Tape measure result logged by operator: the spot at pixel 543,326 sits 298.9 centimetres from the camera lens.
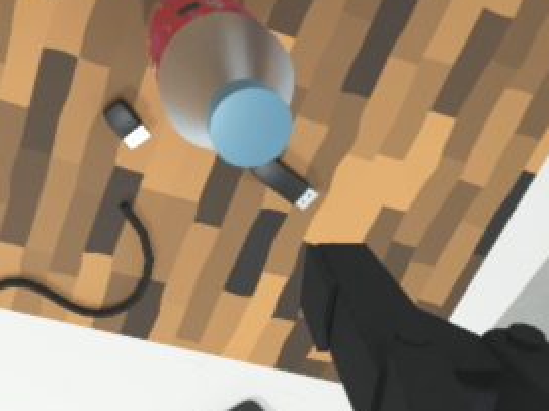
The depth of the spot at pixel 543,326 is 298.9 centimetres.
